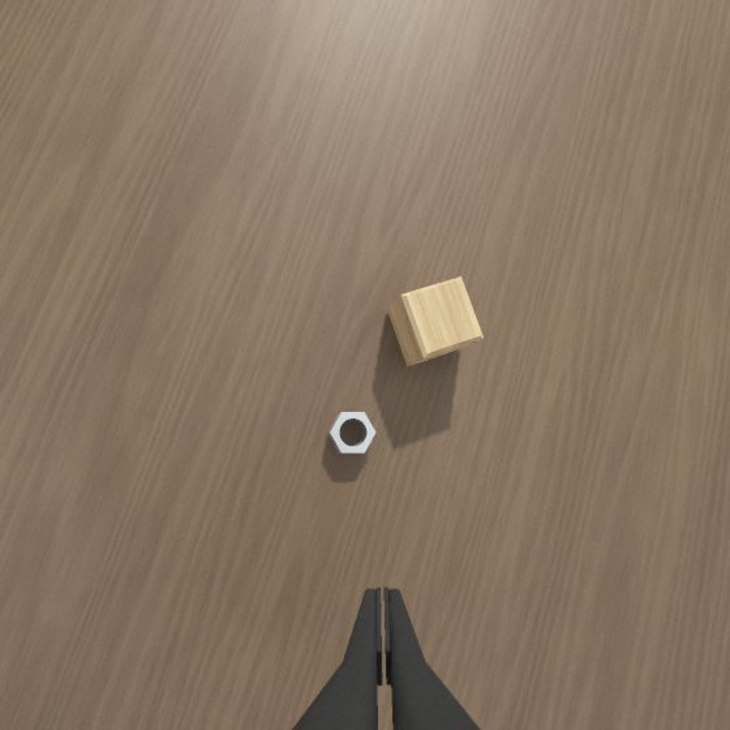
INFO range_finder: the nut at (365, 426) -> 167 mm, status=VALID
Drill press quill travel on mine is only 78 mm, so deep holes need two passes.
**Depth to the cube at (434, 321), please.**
Approximately 161 mm

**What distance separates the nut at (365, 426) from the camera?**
167 mm

